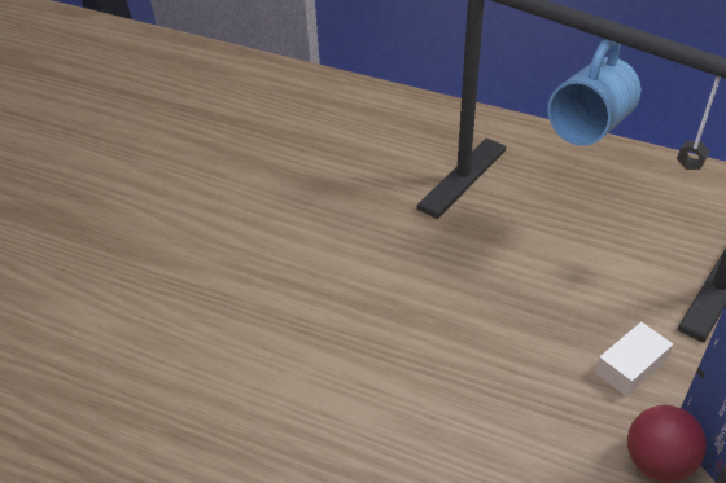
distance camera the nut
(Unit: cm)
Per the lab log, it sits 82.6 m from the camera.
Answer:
It looks closer to 82.6 cm, so I'd double-check that 82.6 m.
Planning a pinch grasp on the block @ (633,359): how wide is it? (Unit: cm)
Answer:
around 4.3 cm
